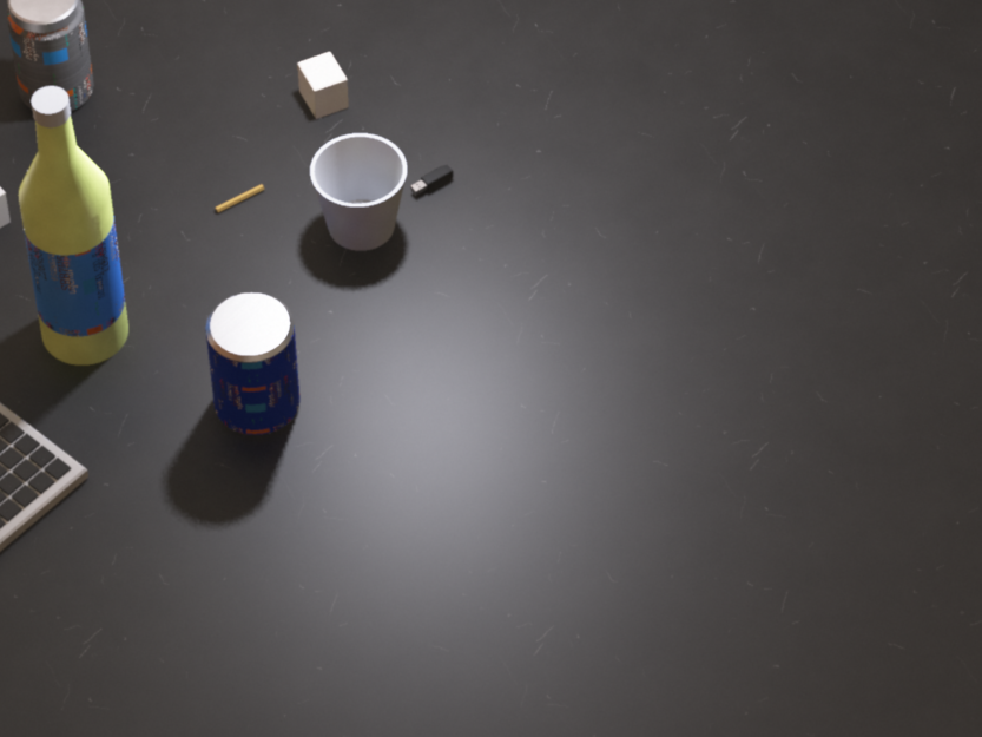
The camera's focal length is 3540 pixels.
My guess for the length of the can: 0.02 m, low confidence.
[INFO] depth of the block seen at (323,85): 3.21 m
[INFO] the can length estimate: 0.12 m
